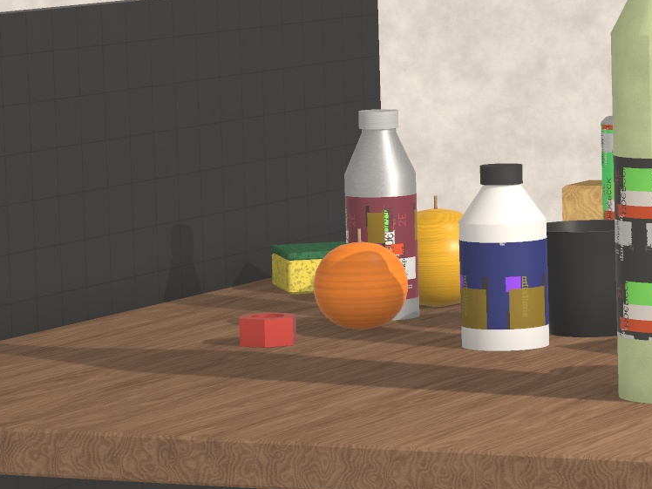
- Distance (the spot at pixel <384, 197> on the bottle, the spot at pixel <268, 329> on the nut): 18 centimetres
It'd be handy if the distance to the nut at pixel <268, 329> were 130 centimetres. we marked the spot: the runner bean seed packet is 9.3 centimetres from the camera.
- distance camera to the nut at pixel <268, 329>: 284 centimetres
